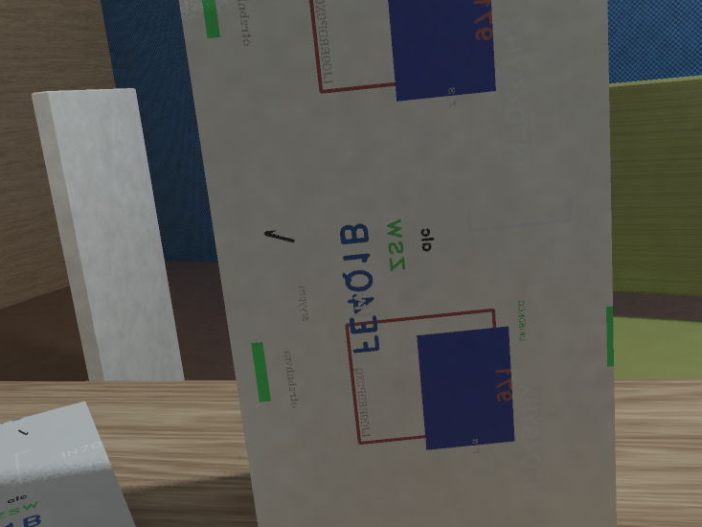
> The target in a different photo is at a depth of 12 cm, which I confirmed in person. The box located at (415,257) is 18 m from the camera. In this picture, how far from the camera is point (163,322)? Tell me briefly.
About 222.7 cm.
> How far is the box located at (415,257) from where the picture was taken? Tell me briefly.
Roughly 18.1 cm. The 18 m figure must have the wrong number or unit.
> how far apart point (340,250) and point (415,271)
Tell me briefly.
My estimate is 2 cm.
